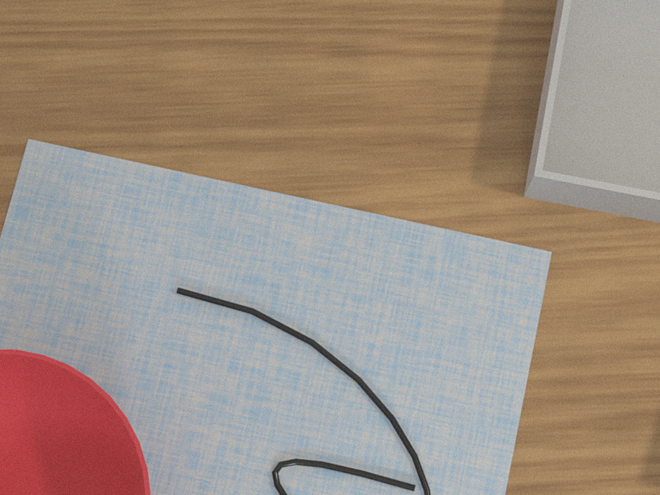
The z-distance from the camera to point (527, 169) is 95 centimeters.
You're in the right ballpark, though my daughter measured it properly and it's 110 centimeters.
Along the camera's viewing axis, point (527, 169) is 110 centimeters out.
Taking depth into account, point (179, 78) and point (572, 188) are 32.1 centimeters apart.
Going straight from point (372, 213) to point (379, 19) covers 16.1 centimeters.
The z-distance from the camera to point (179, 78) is 111.8 centimeters.
